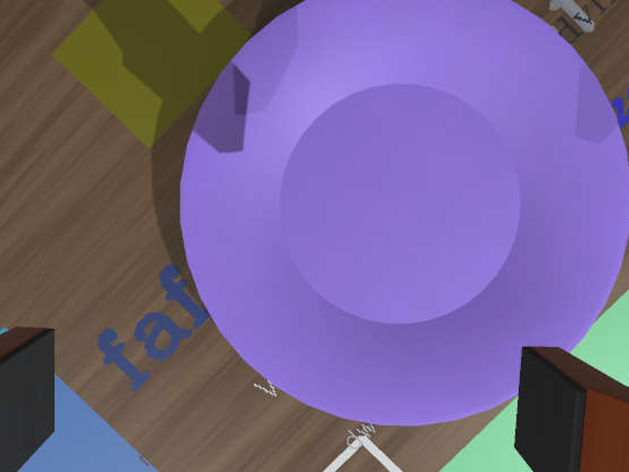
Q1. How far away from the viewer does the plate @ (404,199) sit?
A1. Roughly 9.3 in.

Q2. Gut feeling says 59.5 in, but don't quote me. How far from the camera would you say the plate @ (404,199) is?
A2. Roughly 9.3 in.

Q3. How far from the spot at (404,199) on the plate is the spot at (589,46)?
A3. Roughly 3.6 in.

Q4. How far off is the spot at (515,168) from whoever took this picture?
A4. Roughly 9.2 in.

